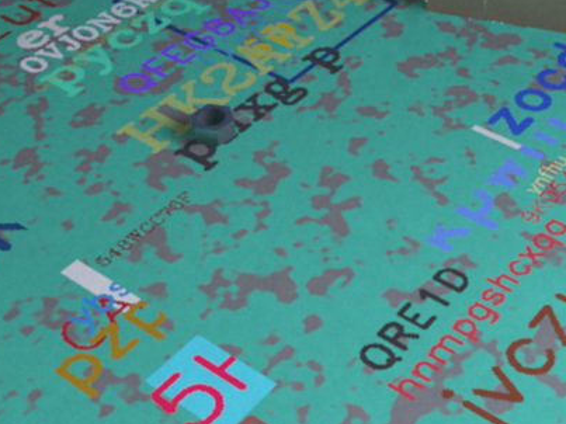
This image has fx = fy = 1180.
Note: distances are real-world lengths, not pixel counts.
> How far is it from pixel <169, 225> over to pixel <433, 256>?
0.06 m
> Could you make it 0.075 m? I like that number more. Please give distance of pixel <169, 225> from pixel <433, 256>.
0.06 m
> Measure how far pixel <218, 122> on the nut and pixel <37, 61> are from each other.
0.058 m
